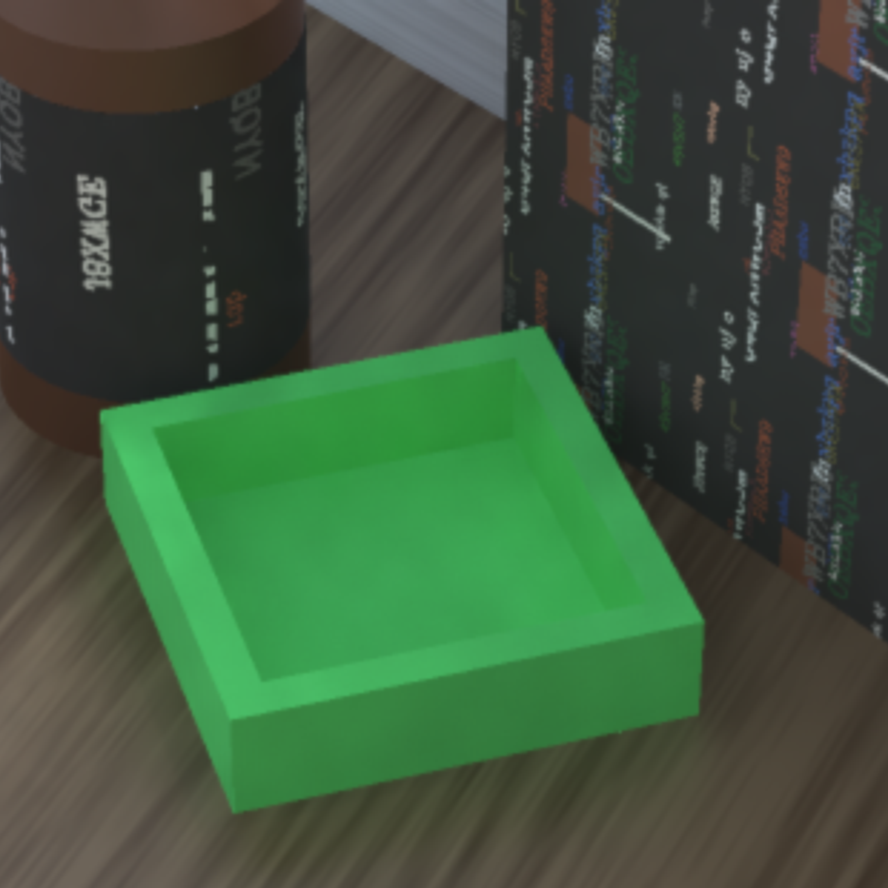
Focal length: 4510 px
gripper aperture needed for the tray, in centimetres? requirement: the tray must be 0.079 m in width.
9.3 centimeters.
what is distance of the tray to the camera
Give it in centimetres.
85.2 centimeters.
